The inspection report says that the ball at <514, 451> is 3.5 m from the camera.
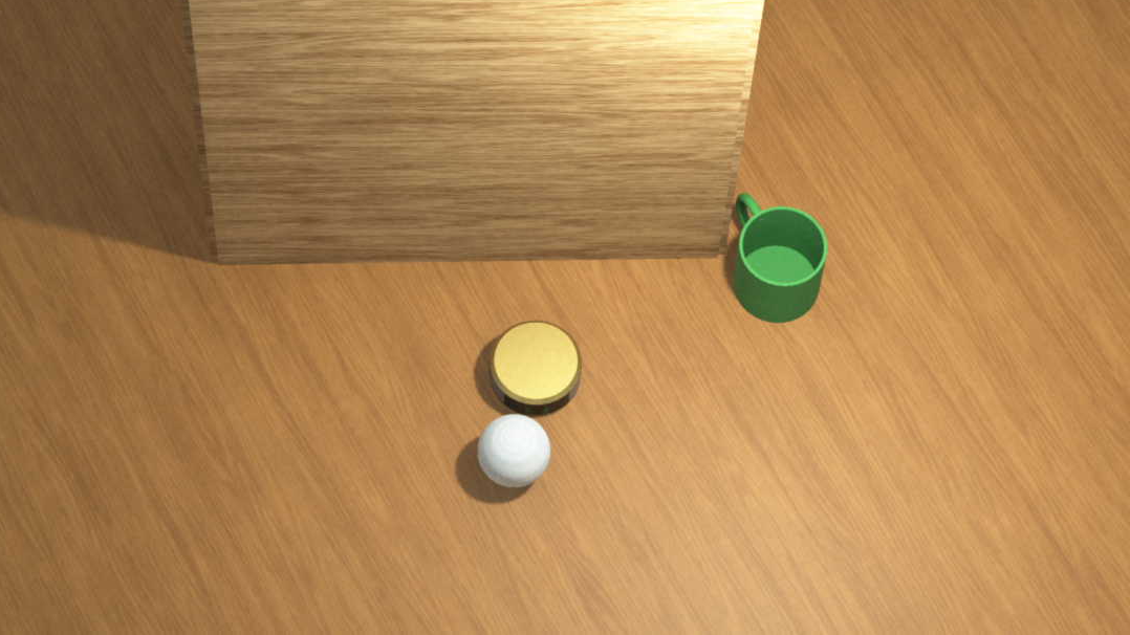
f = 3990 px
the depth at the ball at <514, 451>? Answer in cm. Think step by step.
Distance = 350.0 cm (as stated)
There's nothing to calculate: the depth is 350.0 cm.
